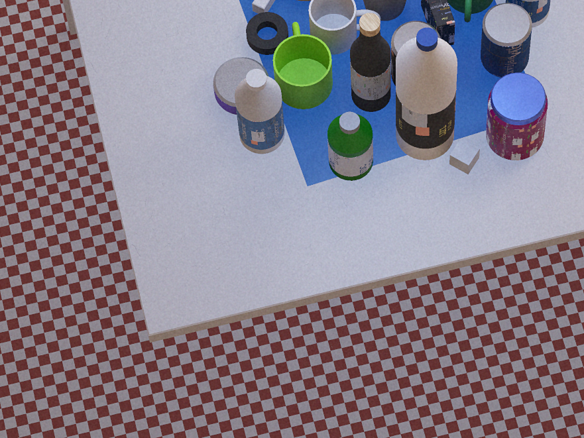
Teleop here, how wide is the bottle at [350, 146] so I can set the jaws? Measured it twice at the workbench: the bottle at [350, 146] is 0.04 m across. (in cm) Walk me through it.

Actual size ≈ 4.0 cm (from the question)
There's nothing to calculate: the width is 4.0 cm.
